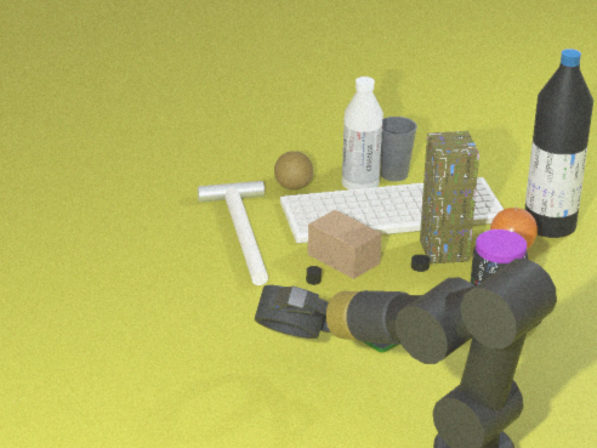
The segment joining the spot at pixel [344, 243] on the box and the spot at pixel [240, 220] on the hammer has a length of 0.2 m.
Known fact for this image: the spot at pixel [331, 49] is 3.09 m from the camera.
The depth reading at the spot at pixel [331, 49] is 3.09 m.
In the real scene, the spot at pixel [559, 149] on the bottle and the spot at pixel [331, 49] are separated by 0.8 m, point to point.
